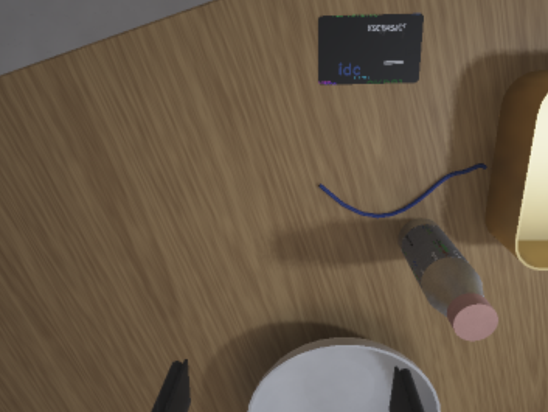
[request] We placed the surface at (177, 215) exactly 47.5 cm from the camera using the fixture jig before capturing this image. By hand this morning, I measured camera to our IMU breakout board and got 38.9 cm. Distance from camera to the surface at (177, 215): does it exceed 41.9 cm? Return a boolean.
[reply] True
